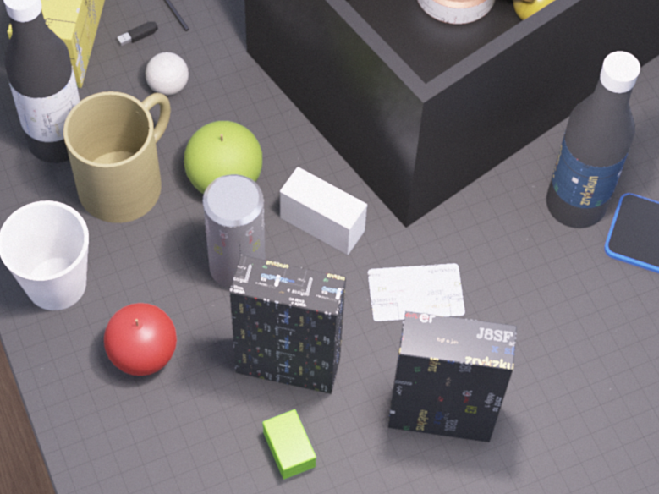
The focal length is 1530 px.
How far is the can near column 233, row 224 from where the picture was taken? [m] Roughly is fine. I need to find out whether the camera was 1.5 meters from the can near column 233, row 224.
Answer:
approx. 1.3 meters
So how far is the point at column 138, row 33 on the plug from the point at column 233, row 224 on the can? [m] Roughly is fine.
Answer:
approx. 0.3 meters
